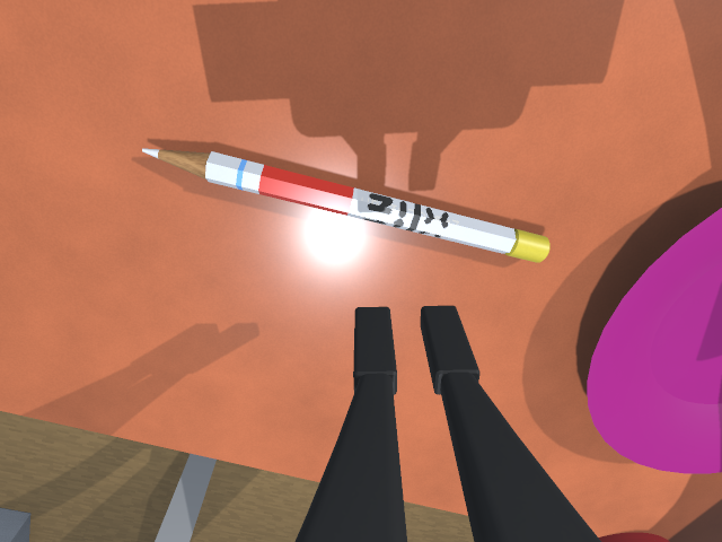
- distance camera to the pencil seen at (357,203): 13.2 cm
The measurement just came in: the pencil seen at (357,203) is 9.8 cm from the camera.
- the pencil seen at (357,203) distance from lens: 9.8 cm
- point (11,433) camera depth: 101.2 cm
